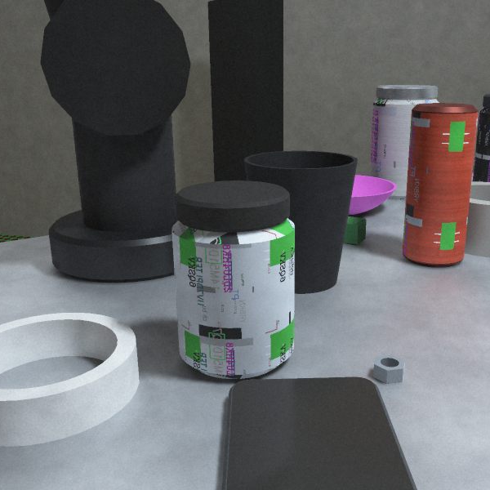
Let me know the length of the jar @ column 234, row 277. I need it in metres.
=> I make the jar @ column 234, row 277 about 0.111 m.
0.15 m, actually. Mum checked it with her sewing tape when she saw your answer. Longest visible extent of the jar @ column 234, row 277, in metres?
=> Using the given value, 0.15 m.
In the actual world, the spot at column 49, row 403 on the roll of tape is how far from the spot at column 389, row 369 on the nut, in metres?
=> I get 0.232 m.
